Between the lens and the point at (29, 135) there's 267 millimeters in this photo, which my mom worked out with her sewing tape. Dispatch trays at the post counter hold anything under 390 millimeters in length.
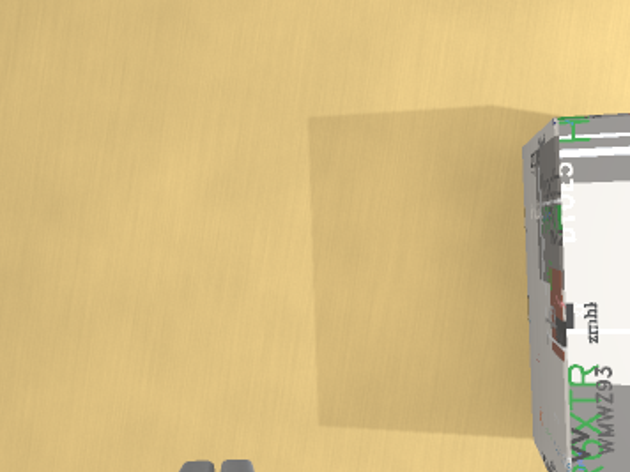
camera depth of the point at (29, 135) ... 267 millimeters
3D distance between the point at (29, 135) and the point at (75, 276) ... 55 millimeters
